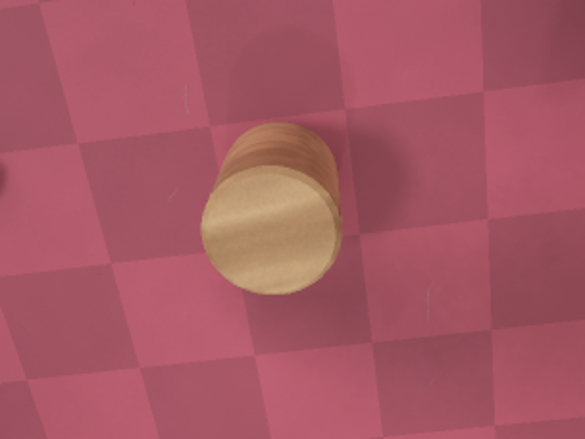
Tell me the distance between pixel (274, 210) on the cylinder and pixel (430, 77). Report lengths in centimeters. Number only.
5.5
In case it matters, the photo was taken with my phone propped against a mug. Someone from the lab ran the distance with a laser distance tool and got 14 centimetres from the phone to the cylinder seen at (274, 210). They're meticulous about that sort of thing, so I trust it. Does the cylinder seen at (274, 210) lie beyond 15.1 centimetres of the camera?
no
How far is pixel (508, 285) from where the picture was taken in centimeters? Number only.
18.6
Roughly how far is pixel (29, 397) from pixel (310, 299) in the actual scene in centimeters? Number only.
8.8
